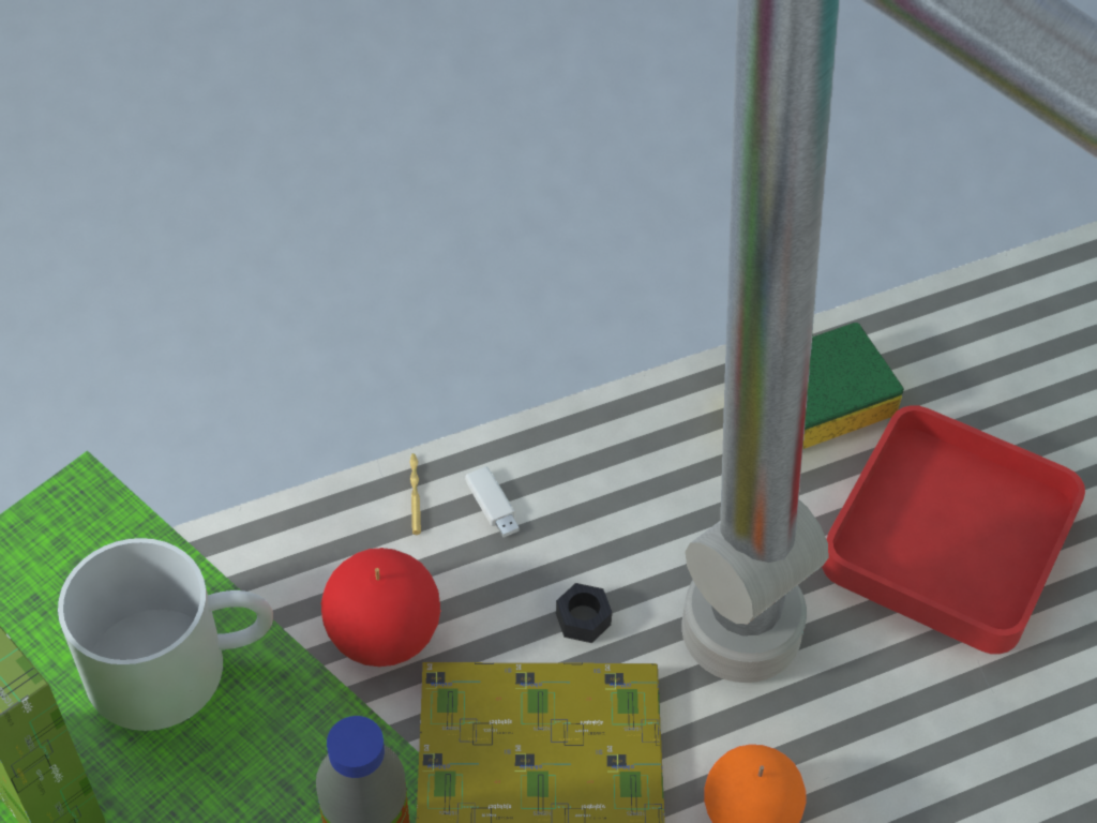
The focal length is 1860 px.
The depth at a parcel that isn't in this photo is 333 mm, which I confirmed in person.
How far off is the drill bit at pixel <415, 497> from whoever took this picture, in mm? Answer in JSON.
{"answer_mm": 1256}
